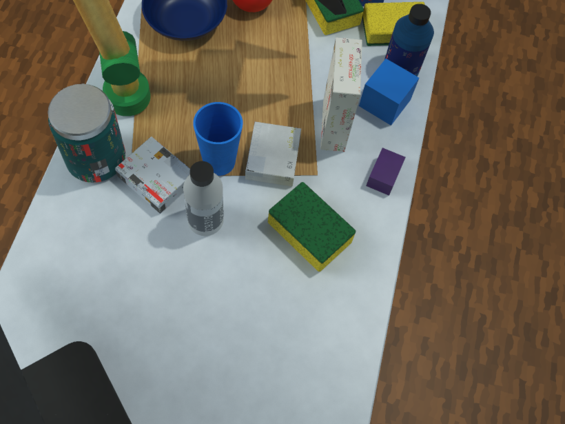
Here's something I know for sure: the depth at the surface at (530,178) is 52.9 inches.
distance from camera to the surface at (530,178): 52.9 inches.
